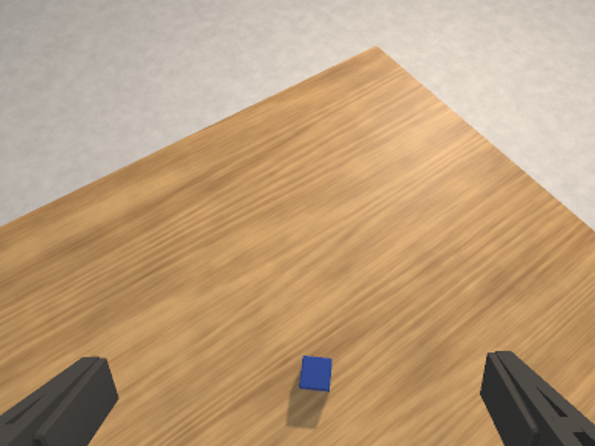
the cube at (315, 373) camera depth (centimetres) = 27.5
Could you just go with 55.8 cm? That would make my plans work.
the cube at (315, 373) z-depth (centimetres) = 27.5
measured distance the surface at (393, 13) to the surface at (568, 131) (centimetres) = 107.6
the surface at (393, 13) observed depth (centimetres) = 185.4
